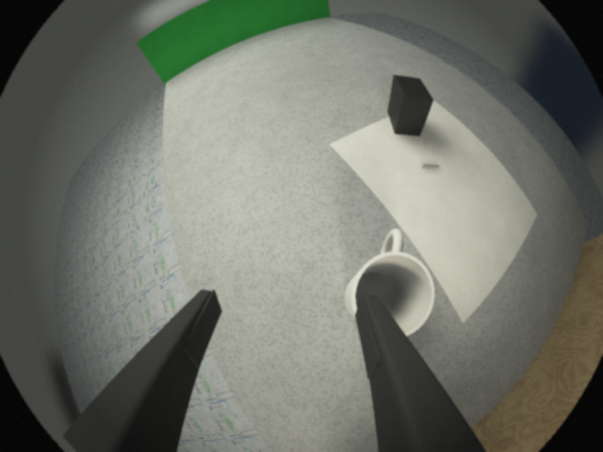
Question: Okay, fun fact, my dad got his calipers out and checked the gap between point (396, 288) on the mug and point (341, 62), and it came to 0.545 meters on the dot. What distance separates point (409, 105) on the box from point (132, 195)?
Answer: I get 2.041 meters.

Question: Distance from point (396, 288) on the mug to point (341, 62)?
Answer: 0.545 meters

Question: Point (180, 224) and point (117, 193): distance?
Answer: 2.069 meters

